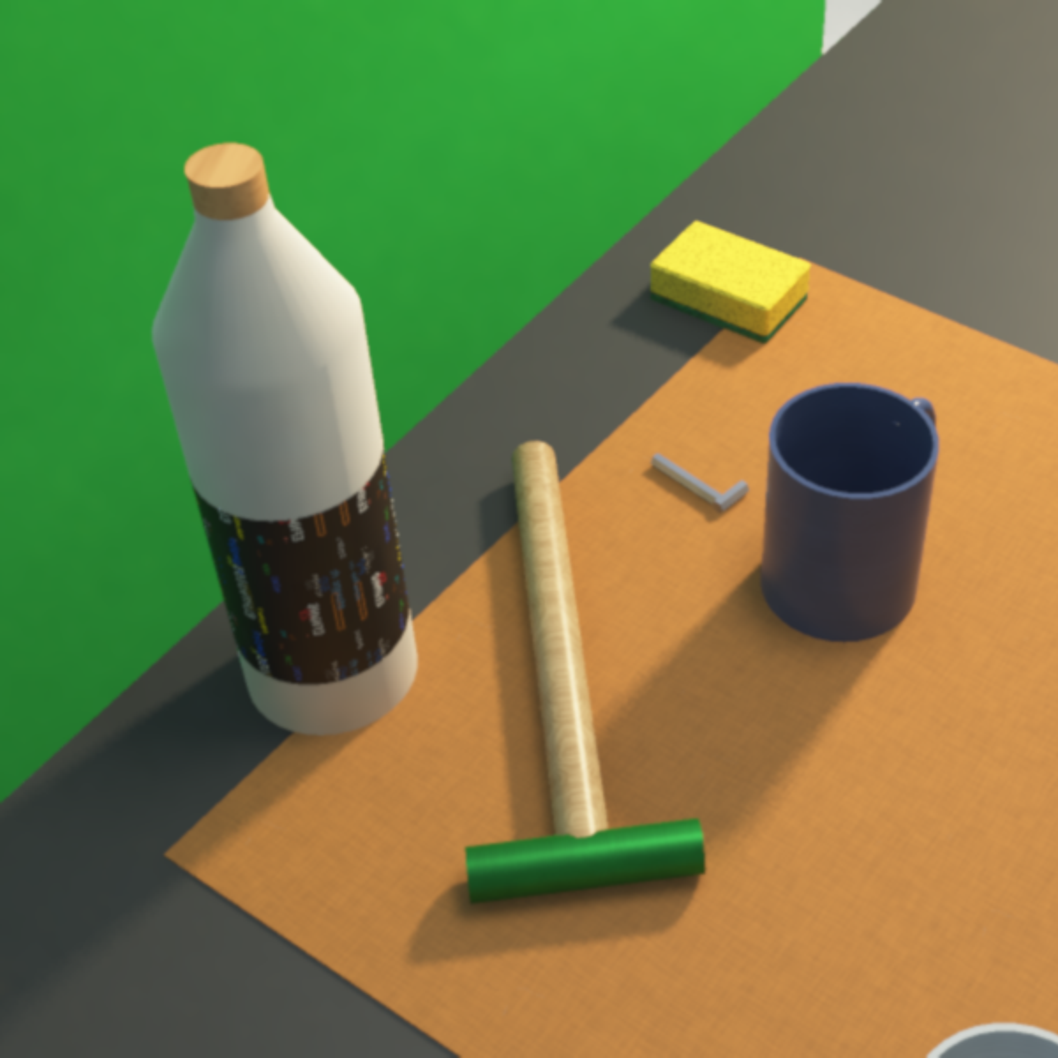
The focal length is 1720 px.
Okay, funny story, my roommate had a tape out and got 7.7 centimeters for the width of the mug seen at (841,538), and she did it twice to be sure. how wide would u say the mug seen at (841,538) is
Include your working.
True span = 7.7 cm (from the question)
So the width is 7.7 cm.
